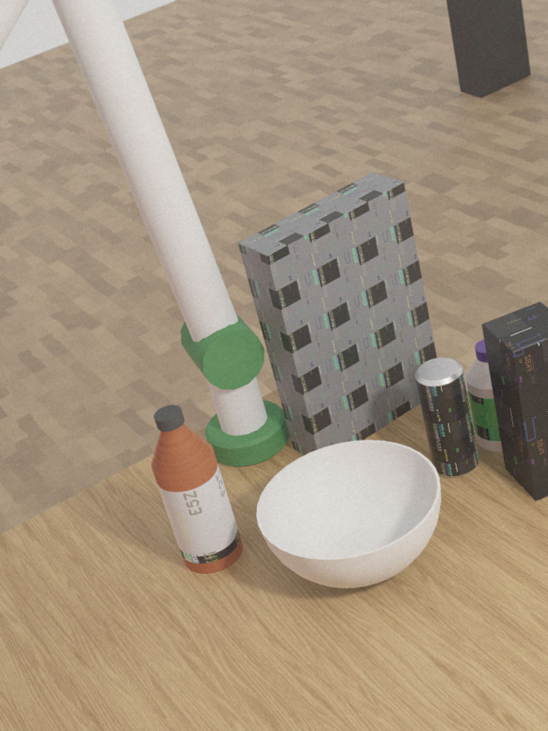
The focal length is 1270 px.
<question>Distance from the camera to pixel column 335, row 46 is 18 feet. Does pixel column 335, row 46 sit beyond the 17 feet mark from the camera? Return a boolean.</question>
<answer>True</answer>
